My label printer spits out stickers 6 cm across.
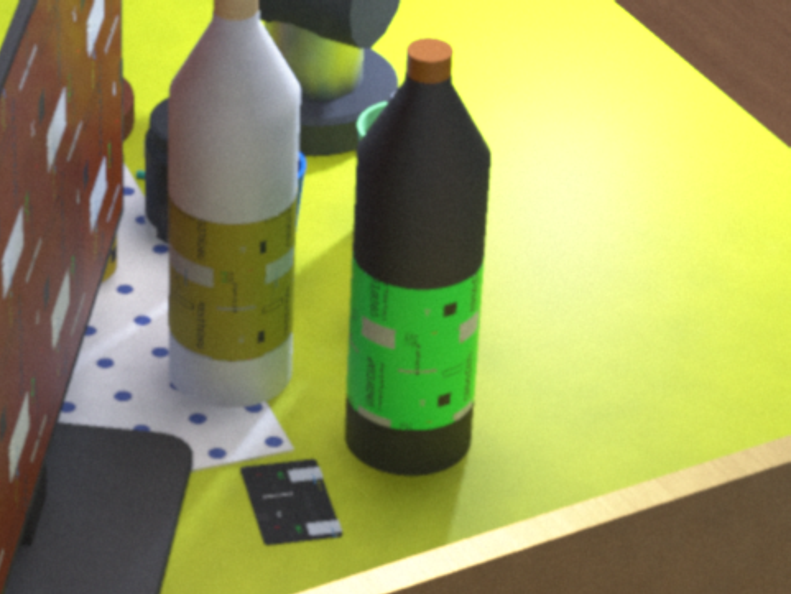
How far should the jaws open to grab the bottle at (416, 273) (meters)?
0.09 m

